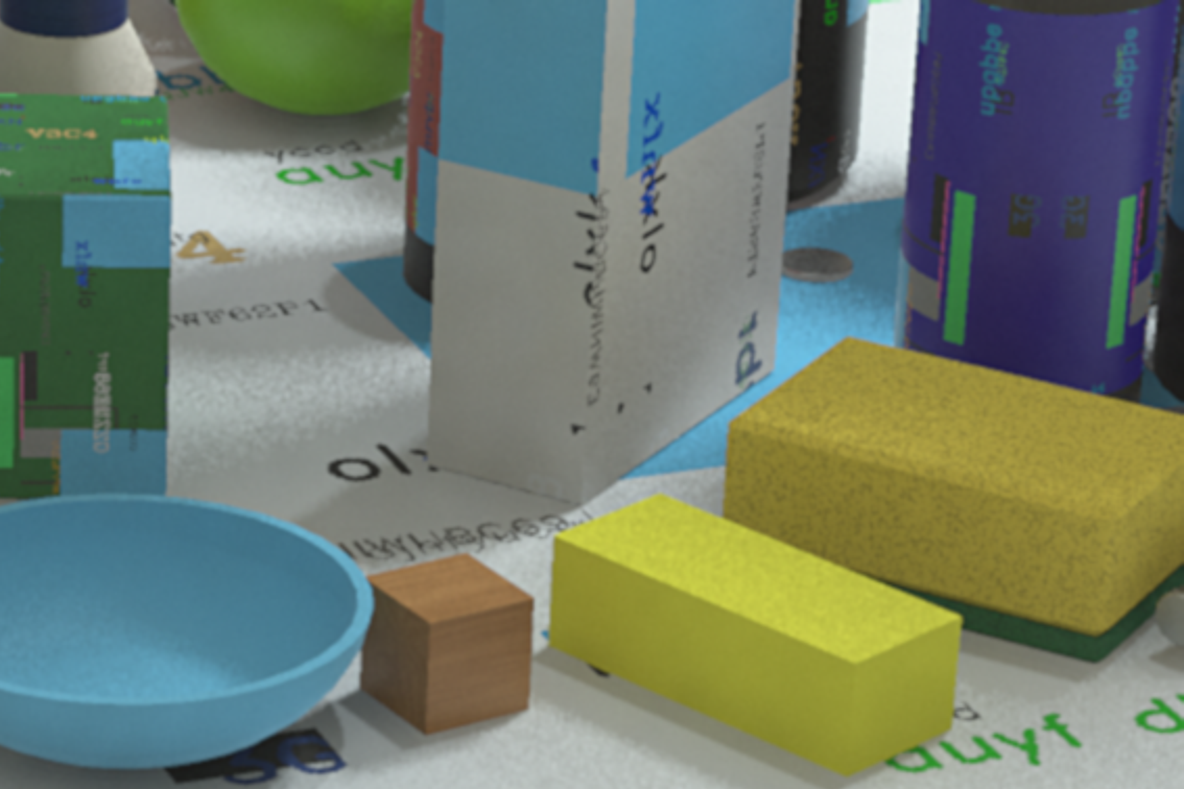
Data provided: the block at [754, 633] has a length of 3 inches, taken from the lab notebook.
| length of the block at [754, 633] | 3 inches. |
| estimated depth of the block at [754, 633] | 39 inches. |
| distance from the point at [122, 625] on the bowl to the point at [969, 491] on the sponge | 6 inches. |
